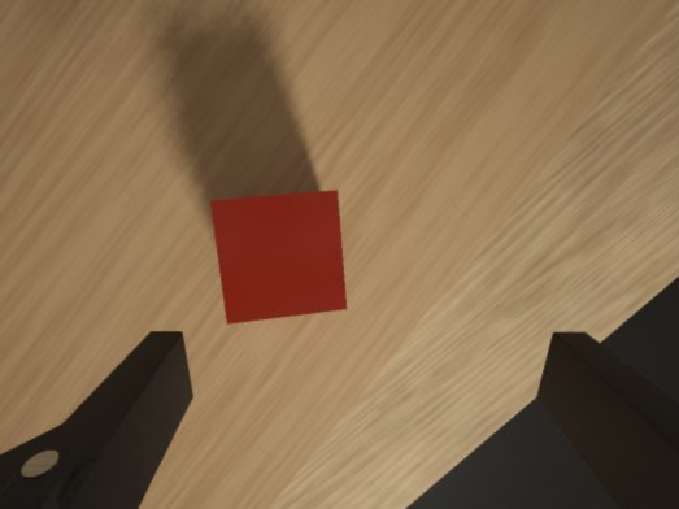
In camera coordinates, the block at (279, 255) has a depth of 12.8 centimetres.
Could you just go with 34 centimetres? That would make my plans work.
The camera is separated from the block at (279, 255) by 12.8 centimetres.
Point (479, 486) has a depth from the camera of 126.7 centimetres.
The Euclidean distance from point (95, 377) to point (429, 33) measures 22.6 centimetres.
